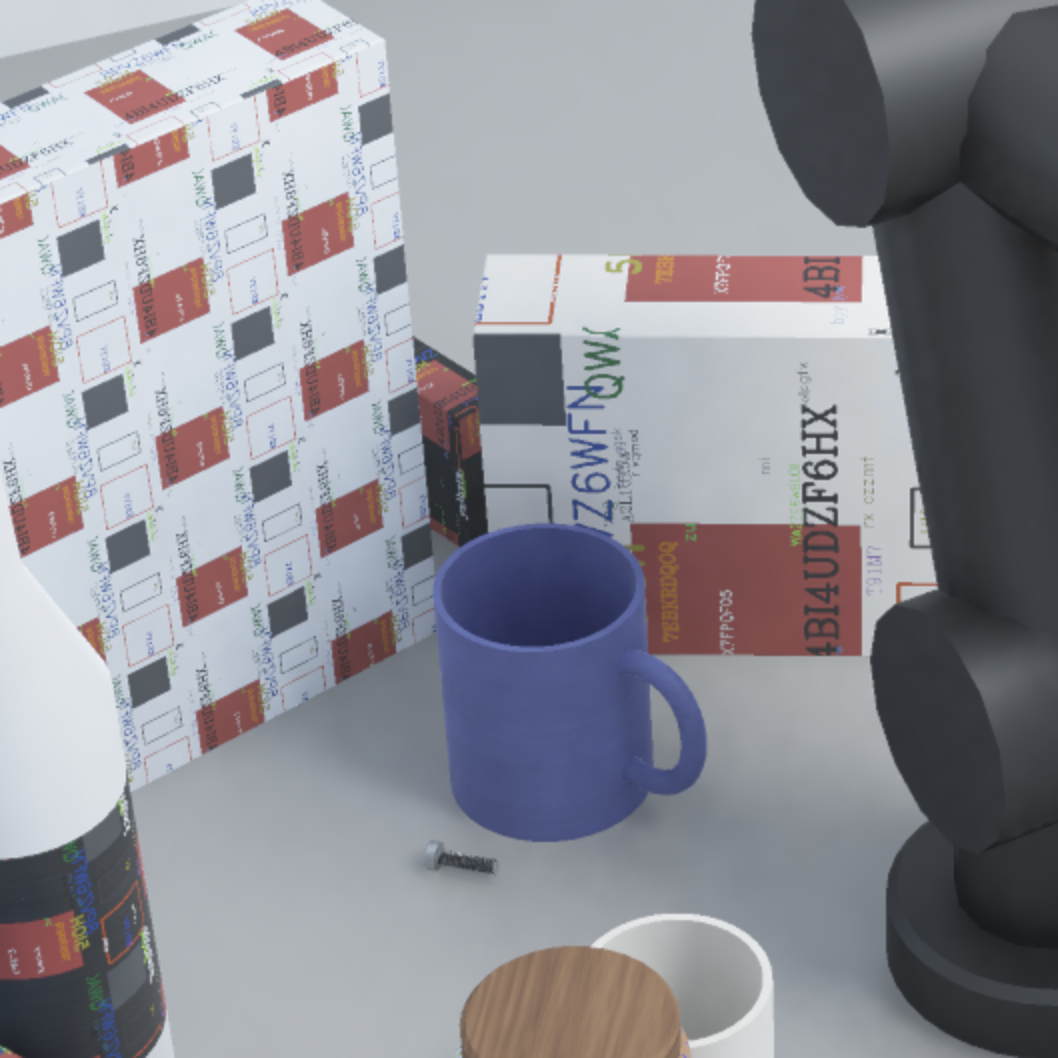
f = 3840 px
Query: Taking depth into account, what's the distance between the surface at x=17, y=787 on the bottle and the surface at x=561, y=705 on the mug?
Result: around 26 cm
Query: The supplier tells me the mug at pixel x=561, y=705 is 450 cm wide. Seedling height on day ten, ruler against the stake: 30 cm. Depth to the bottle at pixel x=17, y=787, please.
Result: around 123 cm
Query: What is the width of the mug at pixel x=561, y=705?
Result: That 450 cm doesn't fit this picture. I'd estimate 9 cm.
